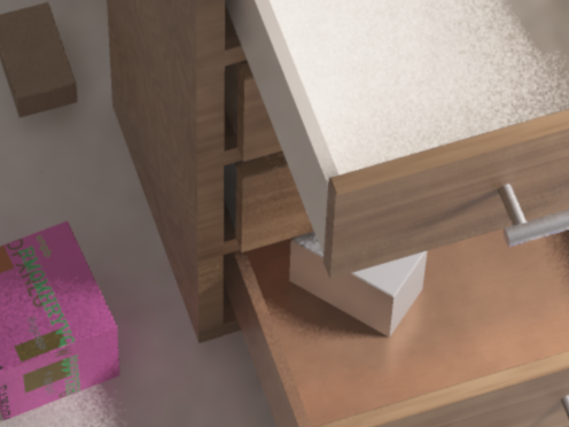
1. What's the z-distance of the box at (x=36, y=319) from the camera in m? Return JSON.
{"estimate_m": 2.15}
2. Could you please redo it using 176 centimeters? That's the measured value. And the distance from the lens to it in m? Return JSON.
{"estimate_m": 1.76}
